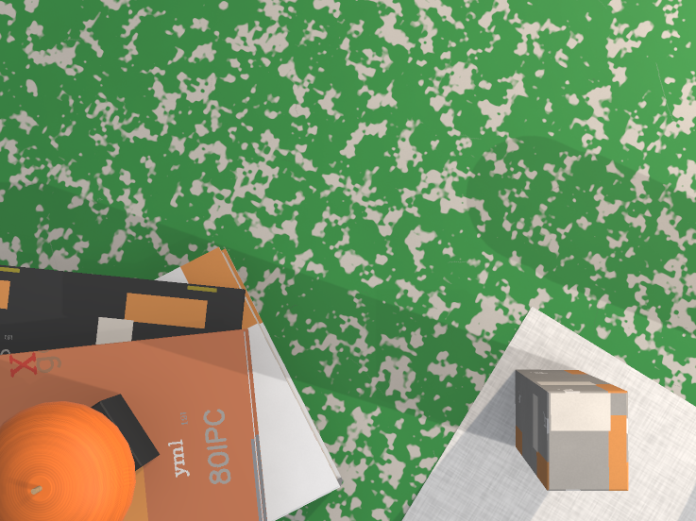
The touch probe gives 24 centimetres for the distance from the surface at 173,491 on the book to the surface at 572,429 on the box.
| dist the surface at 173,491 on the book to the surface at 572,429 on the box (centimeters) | 24 |
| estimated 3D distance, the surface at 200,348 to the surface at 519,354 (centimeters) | 19 |
